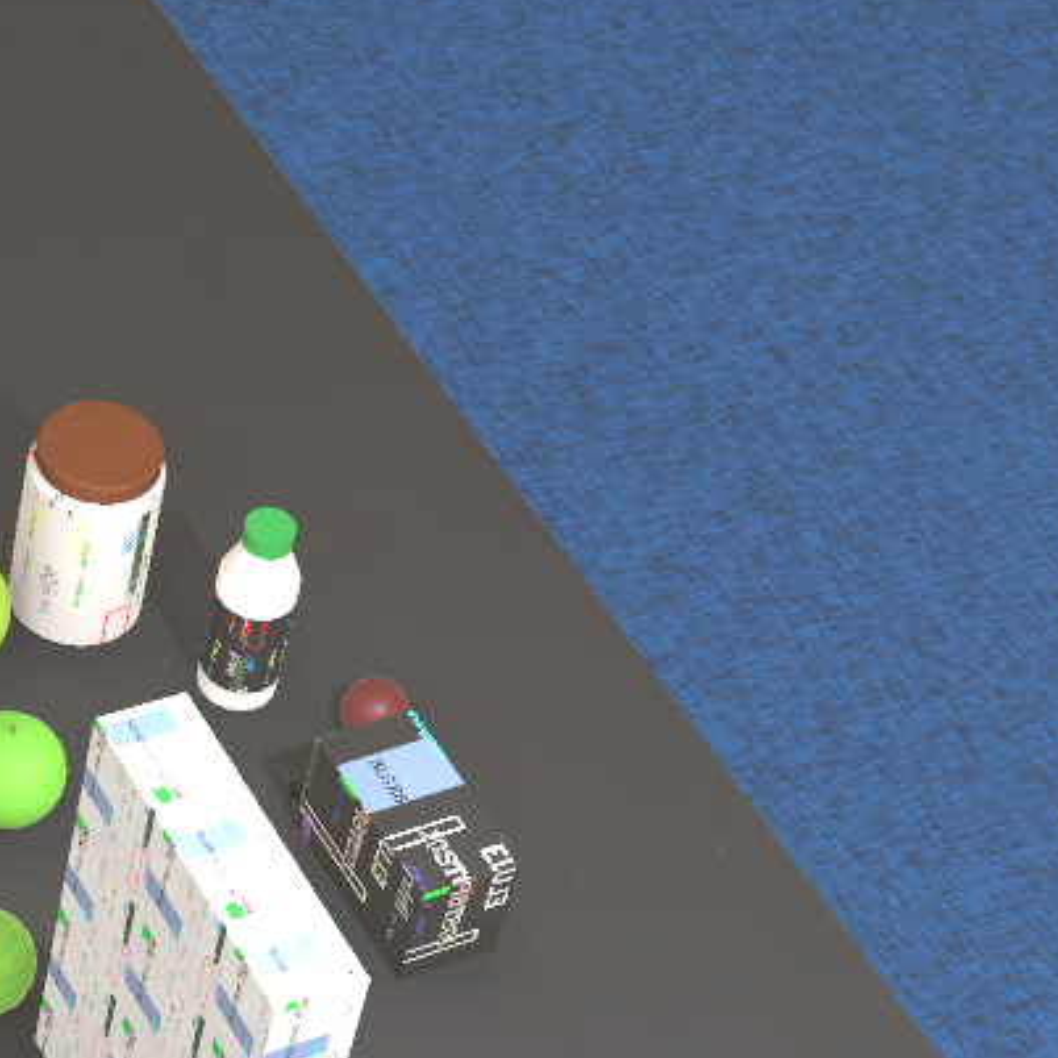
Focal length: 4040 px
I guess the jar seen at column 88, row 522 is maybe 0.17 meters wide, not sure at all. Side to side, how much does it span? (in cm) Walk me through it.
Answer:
Depth ≈ 236.1 cm
Edges: (19, 512), (154, 533)
Size in the image = sqrt((154 - 19)^2 + (533 - 512)^2) = 137 px
Actual size = depth * size in the image / focal length = 236.1 * 137 / 4040 = 8.0 cm
